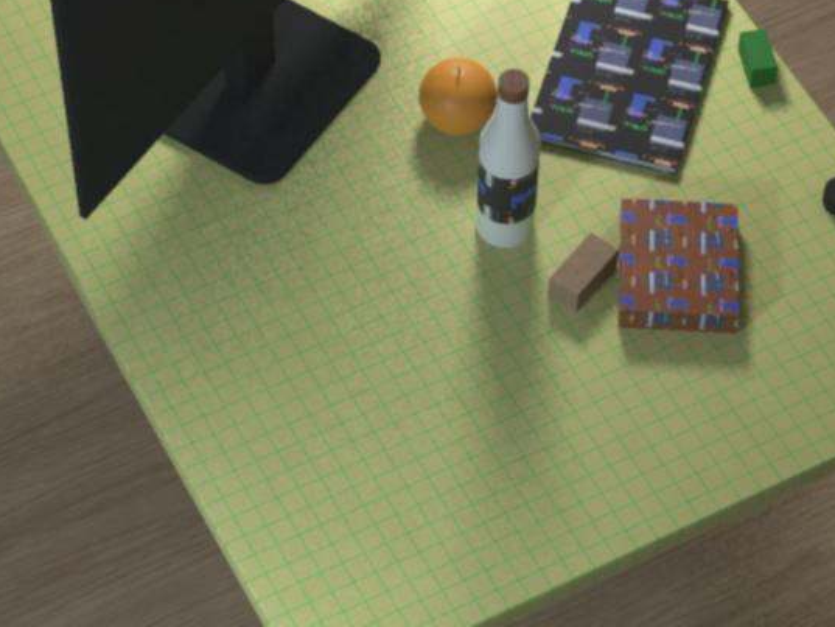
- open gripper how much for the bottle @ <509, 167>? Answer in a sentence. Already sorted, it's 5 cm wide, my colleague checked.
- I'll go with the given 5 cm.
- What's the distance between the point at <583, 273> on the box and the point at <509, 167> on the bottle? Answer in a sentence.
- I get 12 cm.
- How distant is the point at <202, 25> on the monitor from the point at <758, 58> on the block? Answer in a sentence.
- It comes to 51 cm.
